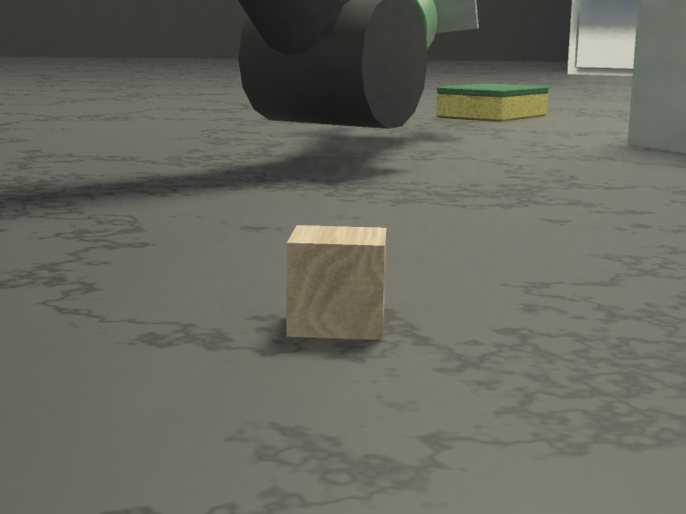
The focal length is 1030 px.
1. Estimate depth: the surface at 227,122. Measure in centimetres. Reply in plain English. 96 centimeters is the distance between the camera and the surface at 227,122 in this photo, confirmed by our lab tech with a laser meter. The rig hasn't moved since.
According to the information above, 96 centimeters.
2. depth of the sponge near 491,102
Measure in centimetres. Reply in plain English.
That's 101.6 centimeters.
